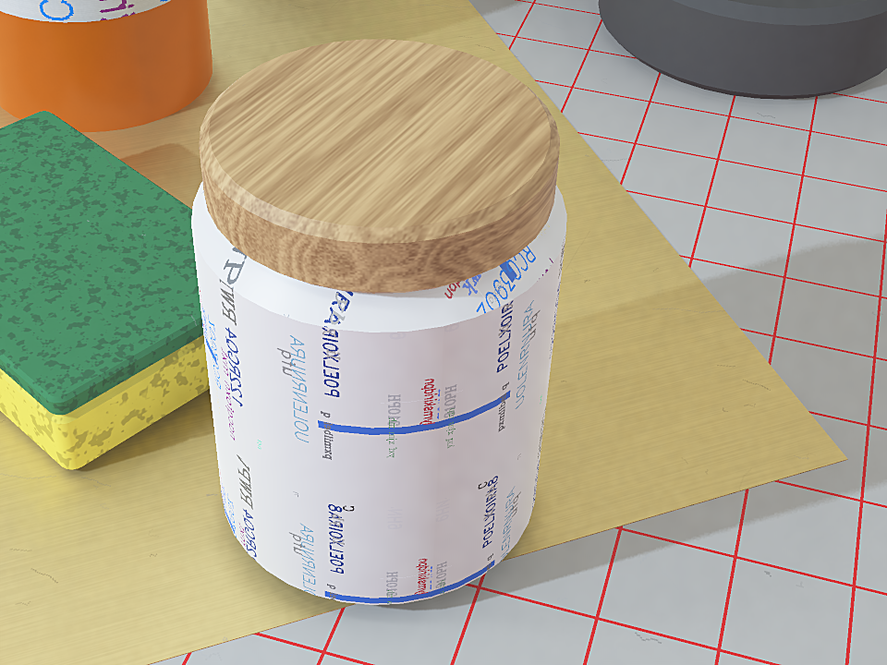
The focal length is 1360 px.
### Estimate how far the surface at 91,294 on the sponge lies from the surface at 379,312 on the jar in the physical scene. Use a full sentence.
Measured point to point, the surface at 379,312 on the jar and the surface at 91,294 on the sponge are 12.5 centimetres apart.

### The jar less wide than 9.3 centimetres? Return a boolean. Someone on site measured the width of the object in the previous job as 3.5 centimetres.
true

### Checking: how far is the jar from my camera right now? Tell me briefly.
Measured from the camera, the jar is 24.6 centimetres away.

